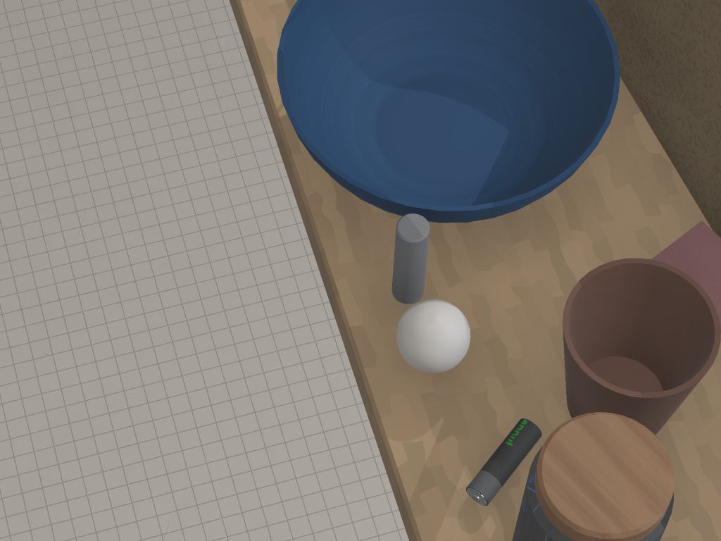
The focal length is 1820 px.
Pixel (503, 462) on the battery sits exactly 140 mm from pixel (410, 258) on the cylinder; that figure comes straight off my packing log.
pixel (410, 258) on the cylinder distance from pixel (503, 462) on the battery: 140 mm
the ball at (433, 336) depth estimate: 1136 mm
